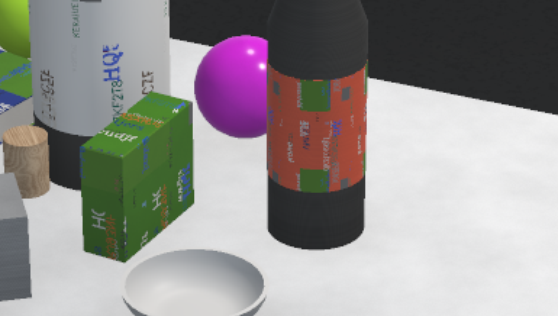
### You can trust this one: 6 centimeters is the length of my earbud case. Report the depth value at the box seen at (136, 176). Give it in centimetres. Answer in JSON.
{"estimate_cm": 167}

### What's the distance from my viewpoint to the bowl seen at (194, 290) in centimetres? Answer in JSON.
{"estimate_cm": 165}

